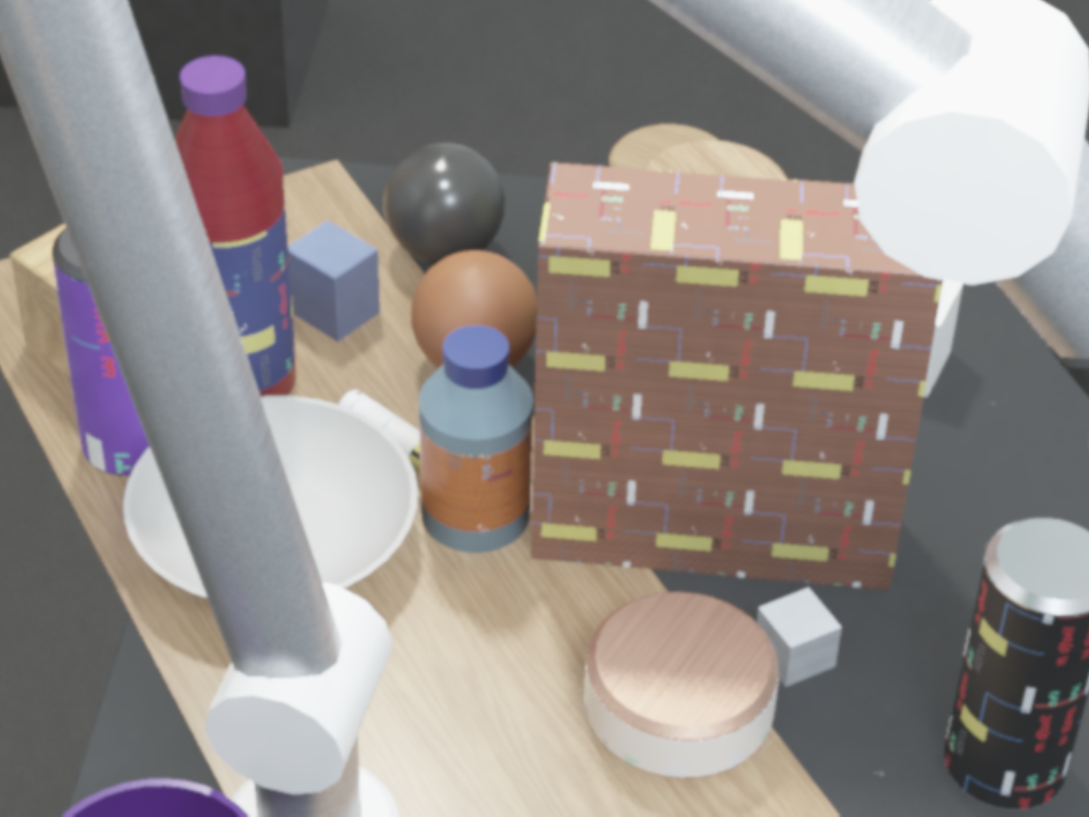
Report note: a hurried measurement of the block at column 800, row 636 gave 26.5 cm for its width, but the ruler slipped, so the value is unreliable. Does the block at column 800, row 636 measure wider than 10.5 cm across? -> No.
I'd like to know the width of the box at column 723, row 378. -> 17.1 cm.
